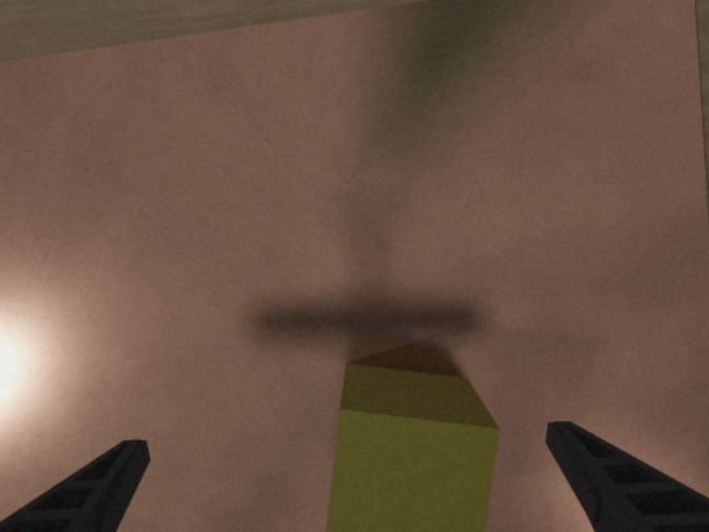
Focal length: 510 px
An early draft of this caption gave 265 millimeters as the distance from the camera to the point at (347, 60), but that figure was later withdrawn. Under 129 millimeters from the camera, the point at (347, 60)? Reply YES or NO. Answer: NO
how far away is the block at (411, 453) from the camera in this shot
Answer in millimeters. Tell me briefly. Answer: Approximately 160 millimeters.
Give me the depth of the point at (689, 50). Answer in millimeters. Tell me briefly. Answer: Close to 196 millimeters.
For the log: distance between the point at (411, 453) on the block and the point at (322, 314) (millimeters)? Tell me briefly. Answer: Straight line: 70 millimeters.
